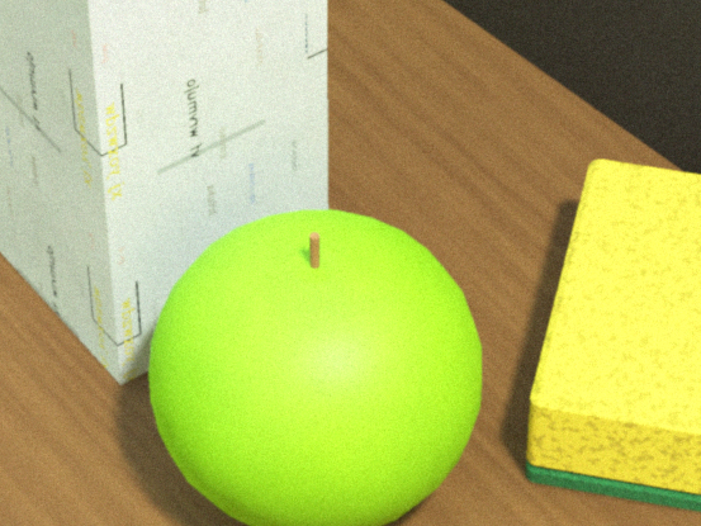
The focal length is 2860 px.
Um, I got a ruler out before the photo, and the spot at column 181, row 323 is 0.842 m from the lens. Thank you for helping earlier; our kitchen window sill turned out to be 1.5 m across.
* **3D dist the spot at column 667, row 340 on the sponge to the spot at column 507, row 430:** 0.062 m.
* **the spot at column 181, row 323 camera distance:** 0.842 m.
